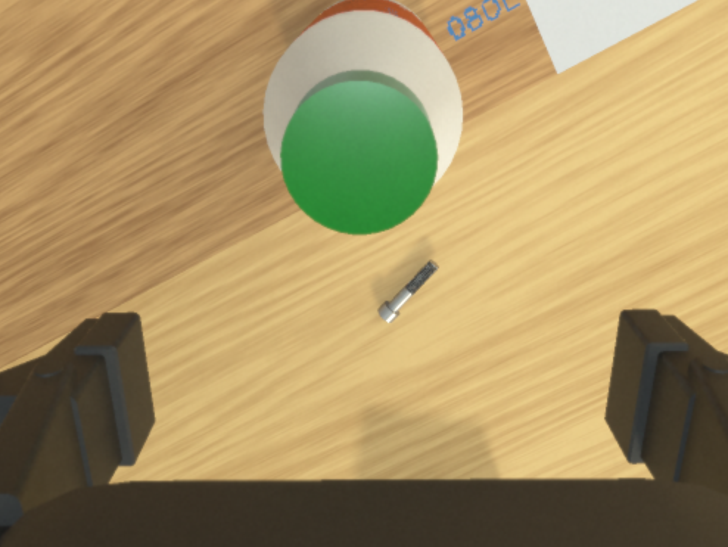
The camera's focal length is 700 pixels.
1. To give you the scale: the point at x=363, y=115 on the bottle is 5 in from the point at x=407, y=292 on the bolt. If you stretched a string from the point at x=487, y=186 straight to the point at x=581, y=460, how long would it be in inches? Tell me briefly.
Straight line: 4.7 in.
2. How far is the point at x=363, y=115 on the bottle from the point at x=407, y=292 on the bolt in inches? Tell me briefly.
It comes to 5 in.
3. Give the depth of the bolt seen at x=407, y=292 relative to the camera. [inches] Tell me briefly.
9.3 in from the camera.
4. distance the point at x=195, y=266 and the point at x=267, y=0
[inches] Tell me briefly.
It comes to 3.5 in.
